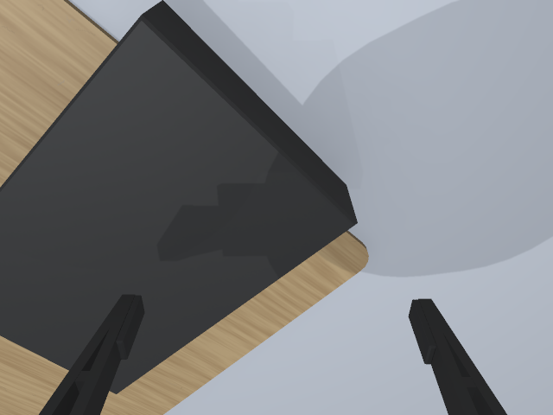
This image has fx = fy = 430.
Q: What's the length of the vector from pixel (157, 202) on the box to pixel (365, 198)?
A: 0.07 m
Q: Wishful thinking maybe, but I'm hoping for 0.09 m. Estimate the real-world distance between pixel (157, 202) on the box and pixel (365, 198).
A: 0.07 m
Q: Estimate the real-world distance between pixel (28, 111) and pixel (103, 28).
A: 0.04 m
